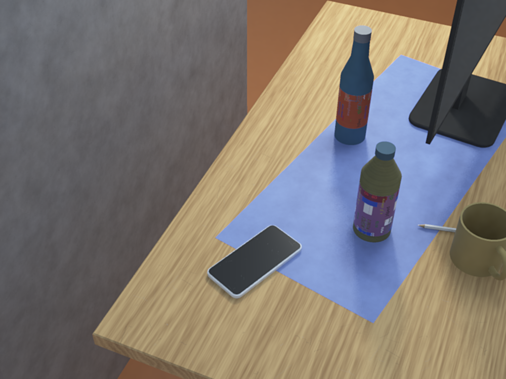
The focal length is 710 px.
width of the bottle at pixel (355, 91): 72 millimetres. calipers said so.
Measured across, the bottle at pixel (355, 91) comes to 72 millimetres.
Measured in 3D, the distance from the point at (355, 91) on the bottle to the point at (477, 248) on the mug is 442 millimetres.
